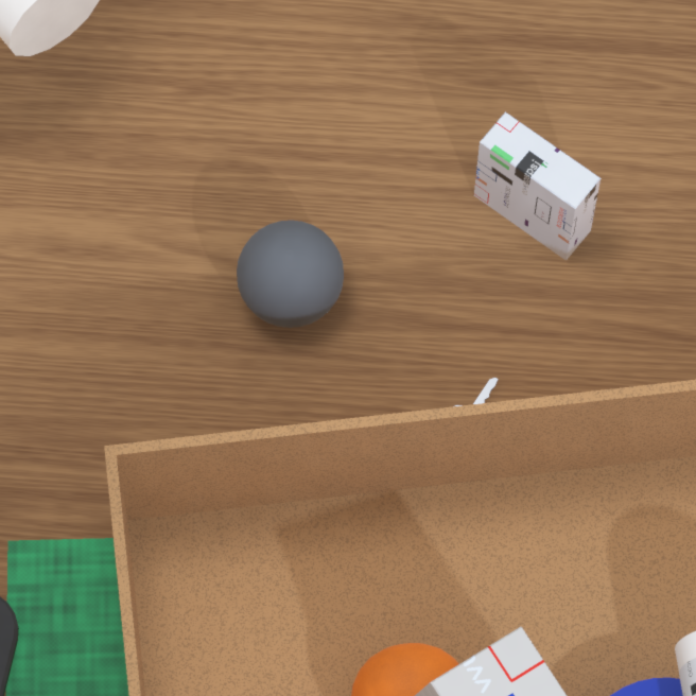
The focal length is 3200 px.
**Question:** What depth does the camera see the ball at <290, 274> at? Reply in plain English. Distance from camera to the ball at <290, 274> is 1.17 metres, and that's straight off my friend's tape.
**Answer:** Along the camera's viewing axis, the ball at <290, 274> is 1.17 metres out.

